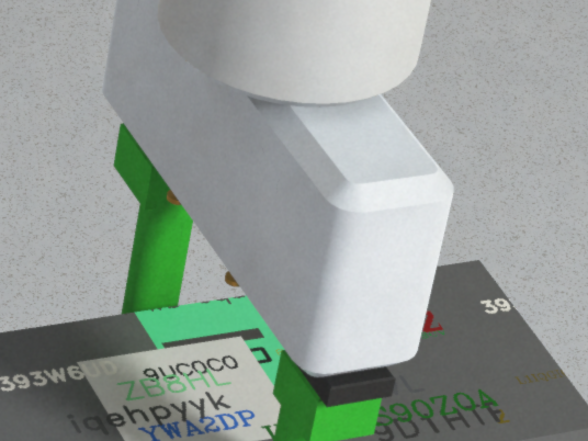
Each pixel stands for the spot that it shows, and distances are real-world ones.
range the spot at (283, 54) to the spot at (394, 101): 33.9 in.
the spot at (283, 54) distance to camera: 31.8 in.
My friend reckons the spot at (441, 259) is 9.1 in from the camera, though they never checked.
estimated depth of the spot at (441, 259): 61.8 in.
